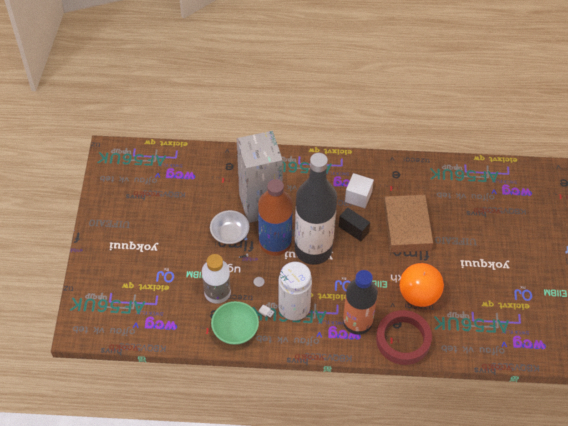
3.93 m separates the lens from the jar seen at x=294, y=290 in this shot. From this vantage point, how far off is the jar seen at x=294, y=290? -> 3.93 m.
